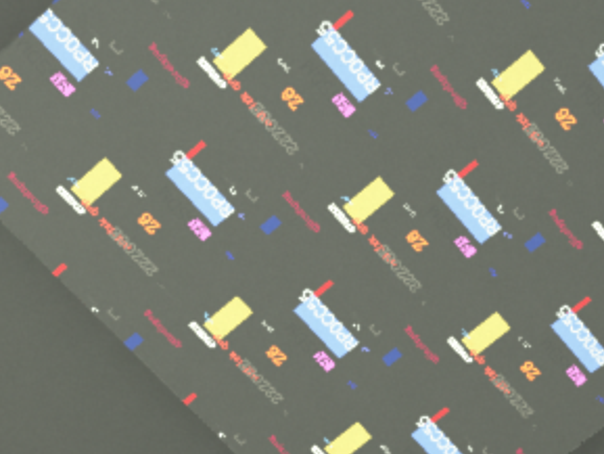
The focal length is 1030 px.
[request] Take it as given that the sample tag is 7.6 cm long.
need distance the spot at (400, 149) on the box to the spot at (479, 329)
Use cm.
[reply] 7.2
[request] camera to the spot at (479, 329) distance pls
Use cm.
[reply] 36.7
